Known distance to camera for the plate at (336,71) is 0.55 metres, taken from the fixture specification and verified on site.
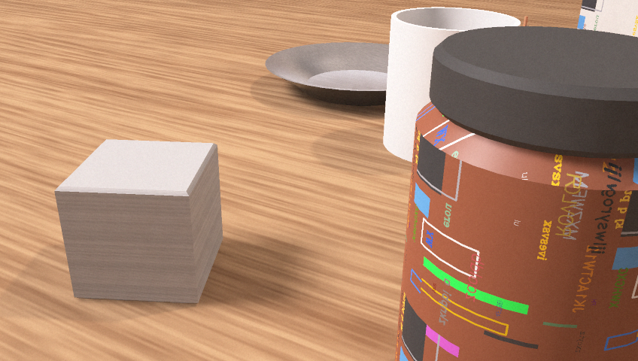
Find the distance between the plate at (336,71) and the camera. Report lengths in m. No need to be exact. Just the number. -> 0.55
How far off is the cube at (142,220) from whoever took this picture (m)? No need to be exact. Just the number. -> 0.23
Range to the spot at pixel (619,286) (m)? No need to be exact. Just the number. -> 0.13
